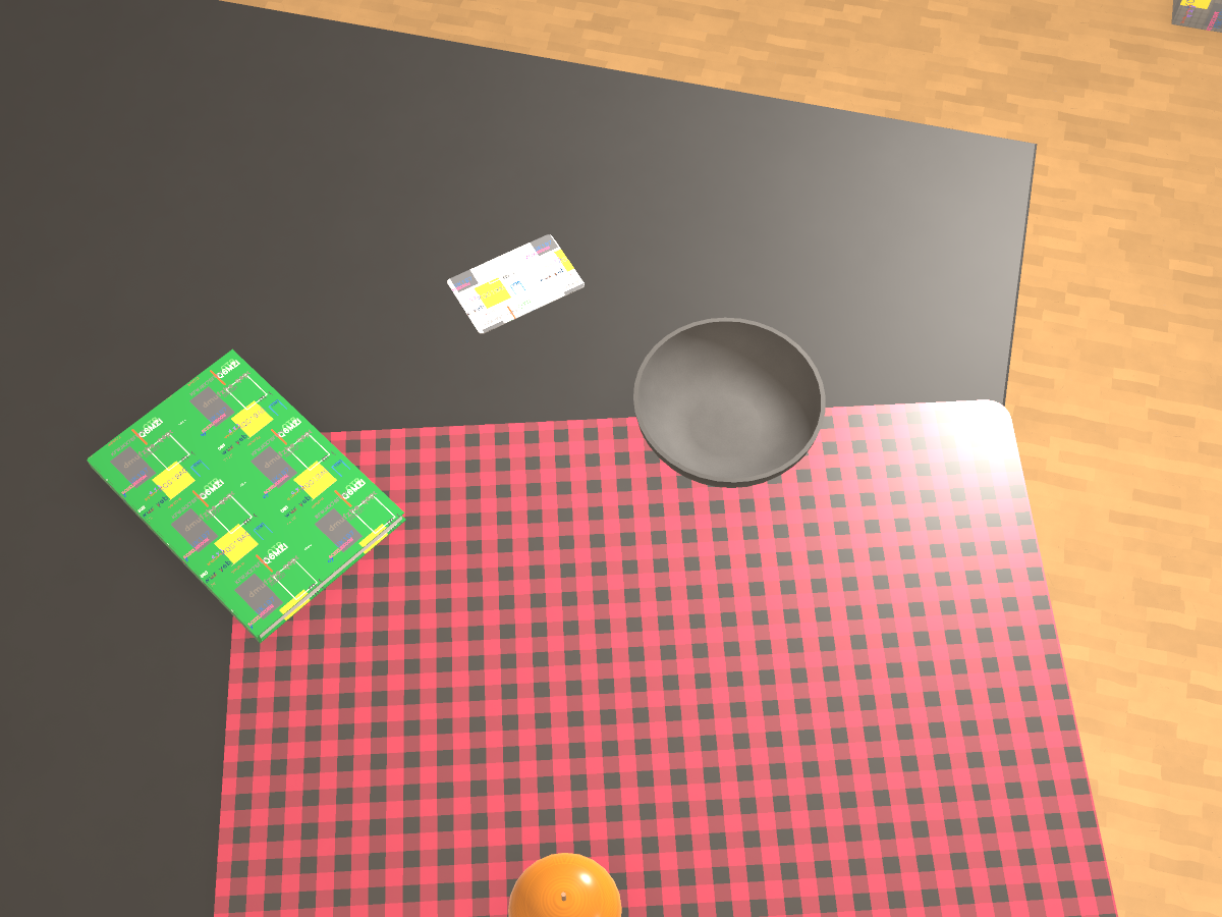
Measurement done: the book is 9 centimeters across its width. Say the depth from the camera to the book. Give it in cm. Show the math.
Physical size ≈ 9.0 cm (your figure)
Opposite edges: (177, 555), (312, 426)
Size in the image = √((312 − 177)² + (555 − 426)²) = 187 px
Focal length ≈ 1540 px
Depth = focal length × physical size ÷ size in the image = 1540 × 9.0 ÷ 187 = 74.1 cm
